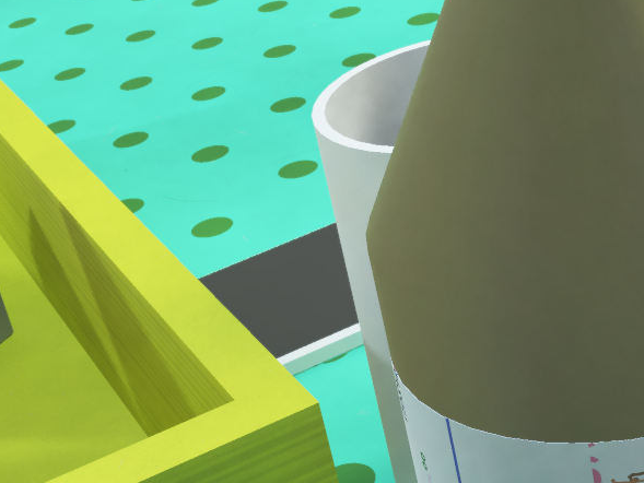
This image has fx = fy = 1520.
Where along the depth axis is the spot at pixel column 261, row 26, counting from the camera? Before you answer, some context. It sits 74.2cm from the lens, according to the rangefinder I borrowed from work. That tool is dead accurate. 74.2cm
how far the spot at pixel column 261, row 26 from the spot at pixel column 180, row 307 40.9cm
